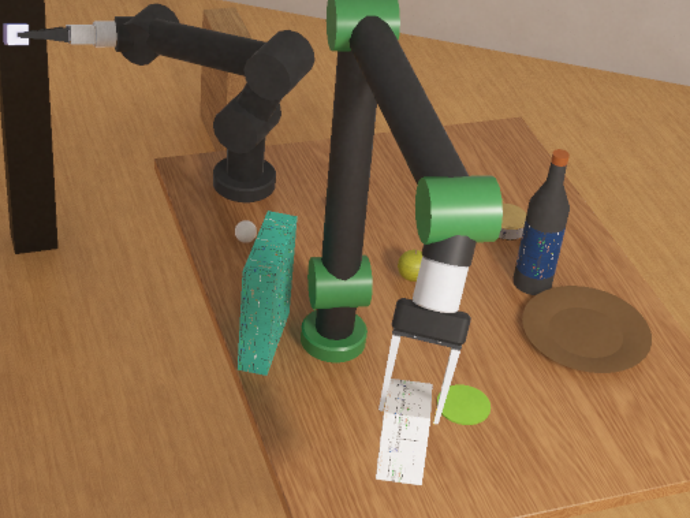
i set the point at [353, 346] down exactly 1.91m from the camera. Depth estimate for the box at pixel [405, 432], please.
approx. 1.43m
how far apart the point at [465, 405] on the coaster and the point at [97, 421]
approx. 1.17m
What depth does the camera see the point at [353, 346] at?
1.91m
